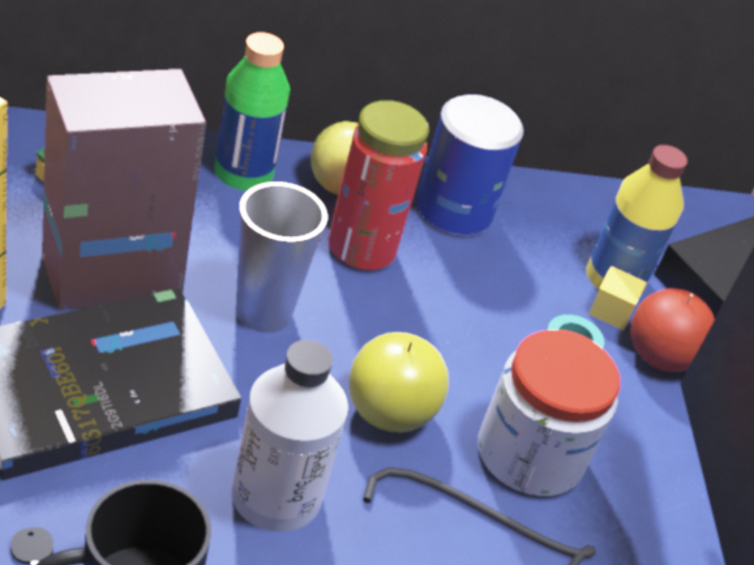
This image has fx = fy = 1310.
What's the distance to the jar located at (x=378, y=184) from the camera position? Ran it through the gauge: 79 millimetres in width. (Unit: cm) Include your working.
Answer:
Physical size = 7.9 cm (from the question)
Edge pixels: (343, 175), (412, 195)
Apparent size = sqrt((412 - 343)^2 + (195 - 175)^2) = 72 px
Distance from the camera = focal length * physical size / apparent size = 1310 * 7.9 / 72 = 143.7 cm
